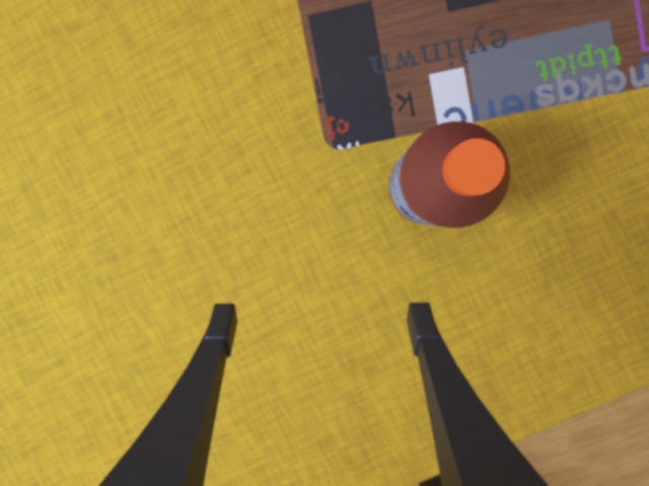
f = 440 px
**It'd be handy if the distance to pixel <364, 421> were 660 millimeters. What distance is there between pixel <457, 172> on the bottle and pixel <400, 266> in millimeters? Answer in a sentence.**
The distance from pixel <457, 172> on the bottle to pixel <400, 266> is 173 millimeters.

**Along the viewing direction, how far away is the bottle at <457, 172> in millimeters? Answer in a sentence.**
Along the camera's viewing axis, the bottle at <457, 172> is 237 millimeters out.

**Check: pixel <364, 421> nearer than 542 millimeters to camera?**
Yep

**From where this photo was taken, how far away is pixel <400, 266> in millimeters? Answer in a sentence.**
Relative to the camera, pixel <400, 266> sits at a depth of 400 millimeters.

